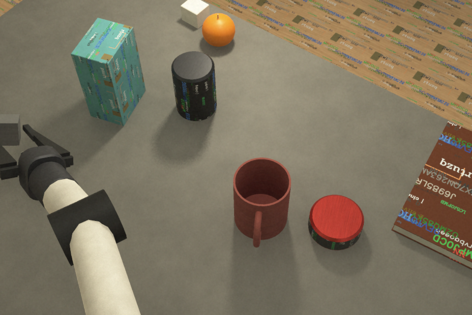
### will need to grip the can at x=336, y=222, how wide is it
83 millimeters

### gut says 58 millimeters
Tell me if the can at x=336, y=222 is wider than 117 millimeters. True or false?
false

